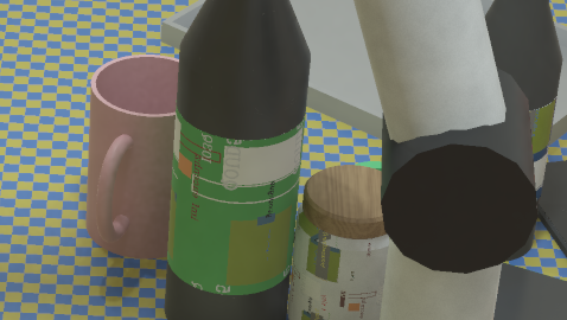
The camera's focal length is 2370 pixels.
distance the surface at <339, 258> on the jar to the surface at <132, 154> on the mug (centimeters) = 15.6
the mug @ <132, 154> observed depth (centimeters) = 146.6
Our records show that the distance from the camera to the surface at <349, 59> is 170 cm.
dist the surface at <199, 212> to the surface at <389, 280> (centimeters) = 14.5
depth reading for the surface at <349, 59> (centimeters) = 170
